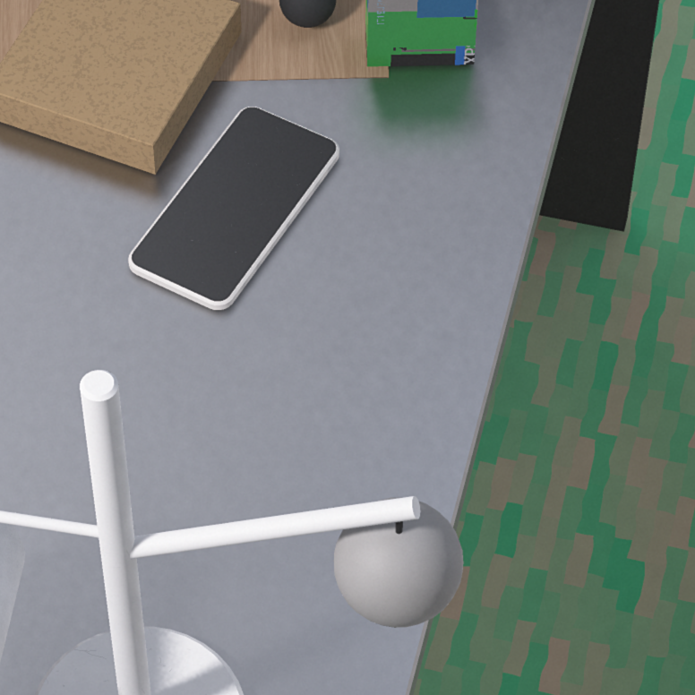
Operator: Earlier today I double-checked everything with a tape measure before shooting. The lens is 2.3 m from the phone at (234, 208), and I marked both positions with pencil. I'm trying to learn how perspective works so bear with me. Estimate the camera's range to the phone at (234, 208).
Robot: 2.3 m
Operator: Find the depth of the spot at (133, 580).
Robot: 1.83 m
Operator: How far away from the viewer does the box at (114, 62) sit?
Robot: 2.36 m
